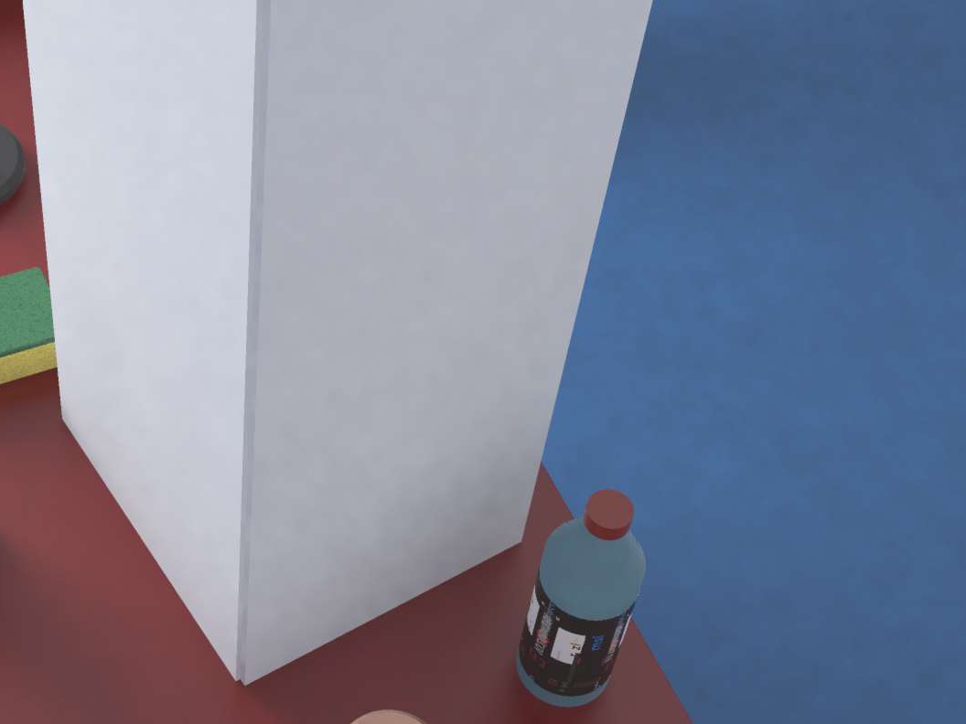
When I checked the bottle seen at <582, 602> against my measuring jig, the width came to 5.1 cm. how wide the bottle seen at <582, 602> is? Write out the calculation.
Actual size ≈ 5.1 cm (from the question)
No estimate is needed, so the answer is 5.1 cm.
